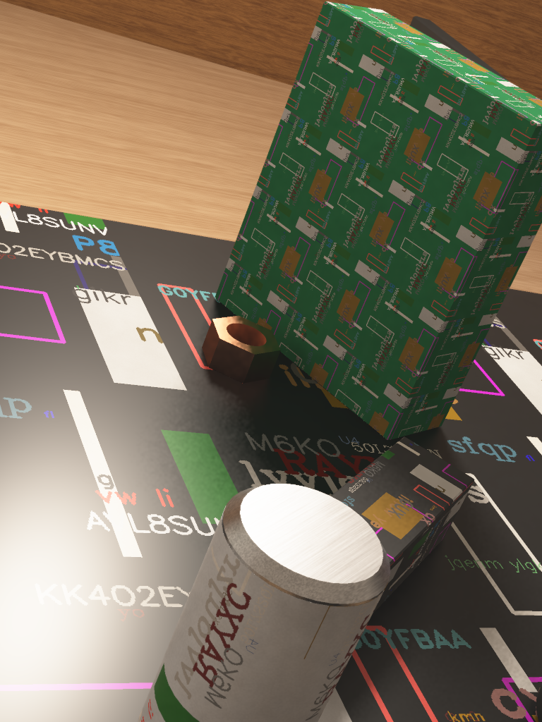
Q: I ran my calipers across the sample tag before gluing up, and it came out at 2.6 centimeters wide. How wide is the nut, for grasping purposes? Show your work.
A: Depth ≈ 71.7 cm
Edges: (206, 335), (274, 363)
Size in pixels = √((274 - 206)² + (363 - 335)²) = 74 px
Focal length ≈ 1220 px
Real size = depth × size in pixels / focal length = 71.7 × 74 / 1220 = 4.3 cm
